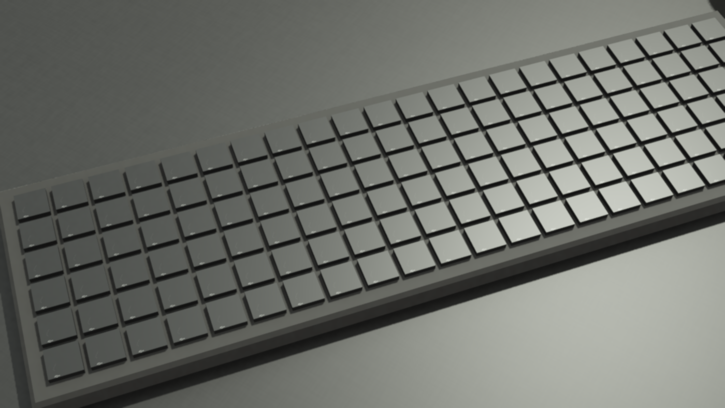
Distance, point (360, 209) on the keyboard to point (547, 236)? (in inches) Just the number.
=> 3.7
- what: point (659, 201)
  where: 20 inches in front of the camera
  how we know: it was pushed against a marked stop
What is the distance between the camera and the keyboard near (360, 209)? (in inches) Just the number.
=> 19.6
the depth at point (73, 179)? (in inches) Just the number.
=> 20.2
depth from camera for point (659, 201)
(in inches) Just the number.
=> 20
